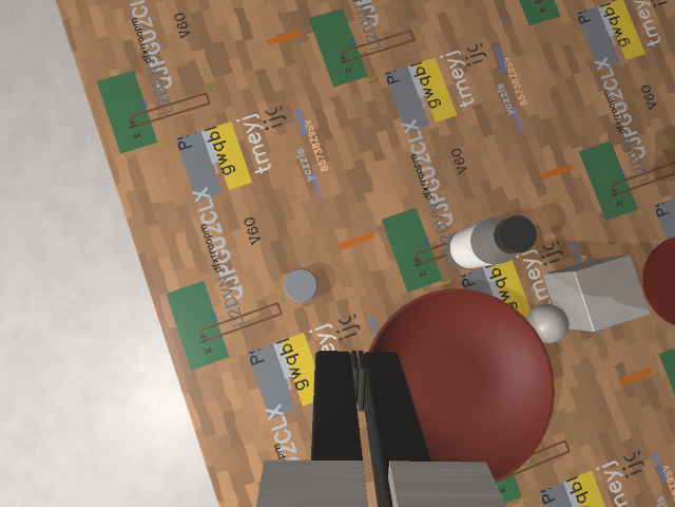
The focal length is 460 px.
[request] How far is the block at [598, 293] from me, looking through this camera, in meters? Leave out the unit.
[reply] 0.44
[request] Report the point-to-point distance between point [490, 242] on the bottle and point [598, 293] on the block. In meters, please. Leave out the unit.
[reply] 0.14
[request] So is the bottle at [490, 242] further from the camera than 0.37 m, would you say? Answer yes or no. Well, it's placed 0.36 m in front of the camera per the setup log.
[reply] No
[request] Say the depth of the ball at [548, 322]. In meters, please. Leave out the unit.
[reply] 0.42
